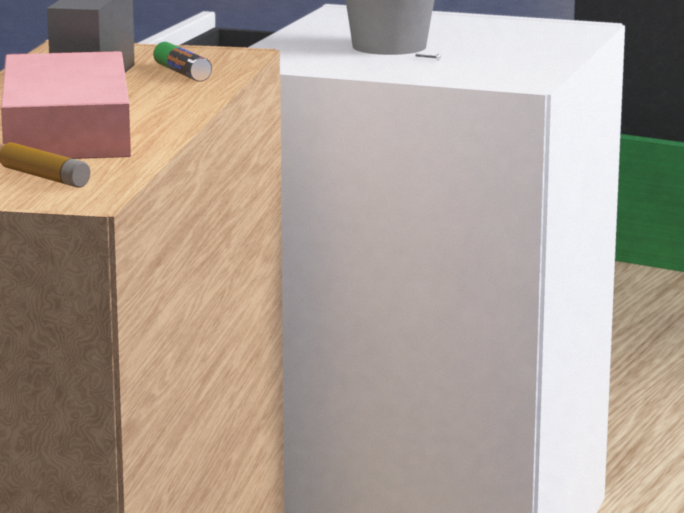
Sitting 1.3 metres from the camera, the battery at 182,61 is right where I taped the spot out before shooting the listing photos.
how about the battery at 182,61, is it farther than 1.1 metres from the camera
Yep.
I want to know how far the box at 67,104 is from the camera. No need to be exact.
1.1 metres.
